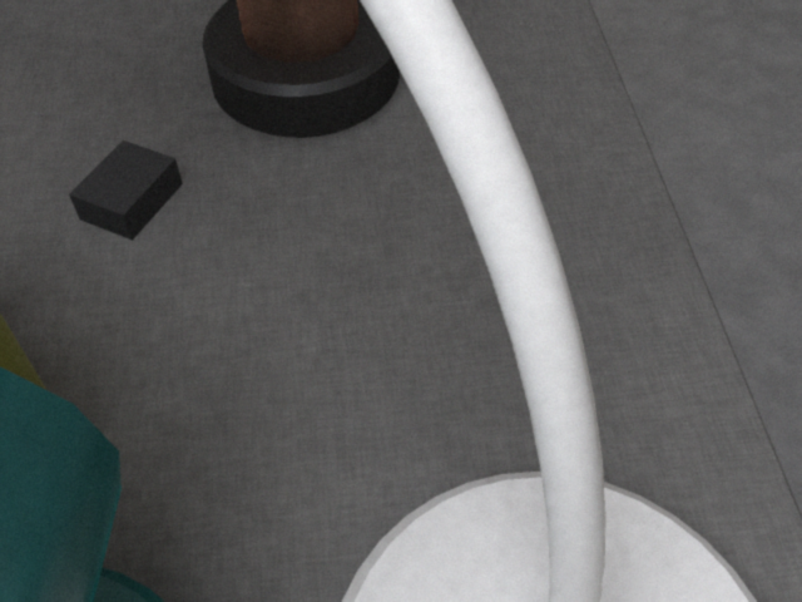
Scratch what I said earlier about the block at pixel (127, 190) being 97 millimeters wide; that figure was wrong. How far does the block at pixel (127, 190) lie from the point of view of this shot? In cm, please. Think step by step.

Real size ≈ 4.8 cm
Edge pixels: (93, 225), (159, 152)
Size in pixels = √((159 - 93)² + (225 - 152)²) = 98 px
Focal length ≈ 890 px
Depth = focal length · real size / size in pixels = 890 · 4.8 / 98 = 43.6 cm
